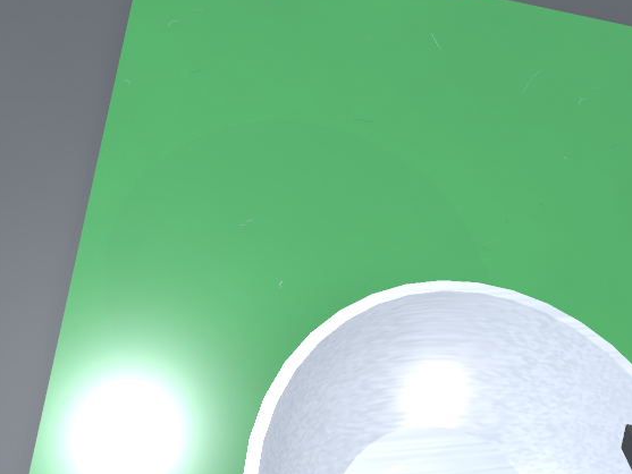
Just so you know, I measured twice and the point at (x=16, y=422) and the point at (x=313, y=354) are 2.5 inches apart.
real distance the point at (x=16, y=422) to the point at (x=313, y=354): 2.5 inches.
